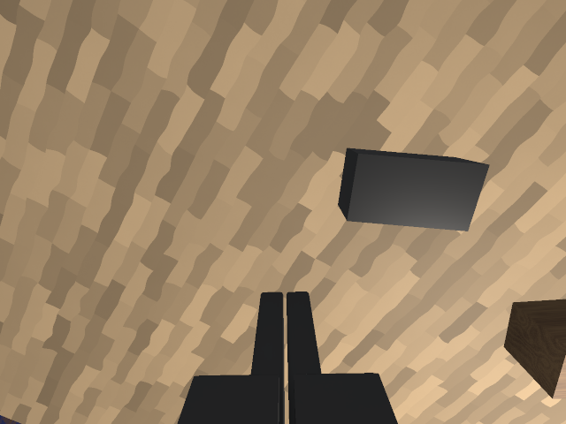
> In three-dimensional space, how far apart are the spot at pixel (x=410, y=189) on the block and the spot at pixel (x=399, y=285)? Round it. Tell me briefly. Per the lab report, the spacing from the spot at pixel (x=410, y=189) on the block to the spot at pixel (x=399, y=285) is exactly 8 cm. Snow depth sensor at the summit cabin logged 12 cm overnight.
I get 8 cm.
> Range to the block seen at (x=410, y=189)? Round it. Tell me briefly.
13 cm from the camera.
